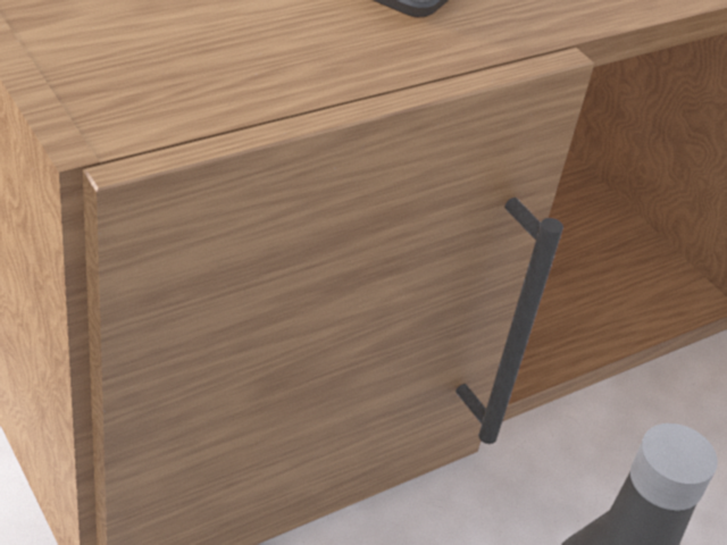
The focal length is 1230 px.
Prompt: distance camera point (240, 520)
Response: 66.8 cm

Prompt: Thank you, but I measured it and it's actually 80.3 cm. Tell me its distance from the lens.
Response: 80.3 cm

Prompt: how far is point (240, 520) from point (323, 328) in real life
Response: 16.8 cm

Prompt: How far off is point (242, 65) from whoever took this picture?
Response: 63.8 cm

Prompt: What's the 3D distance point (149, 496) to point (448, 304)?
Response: 21.6 cm

